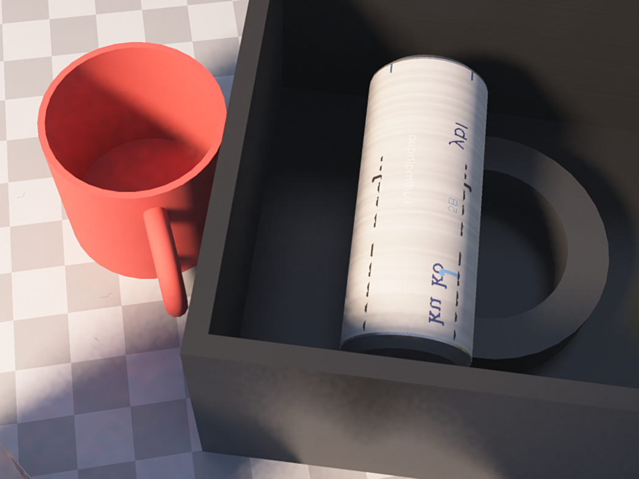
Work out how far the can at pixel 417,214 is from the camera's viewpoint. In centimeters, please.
40.9 cm
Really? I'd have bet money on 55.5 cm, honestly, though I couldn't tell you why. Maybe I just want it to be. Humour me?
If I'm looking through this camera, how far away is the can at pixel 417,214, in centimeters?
40.9 cm
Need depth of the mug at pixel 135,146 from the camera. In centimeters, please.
50.8 cm
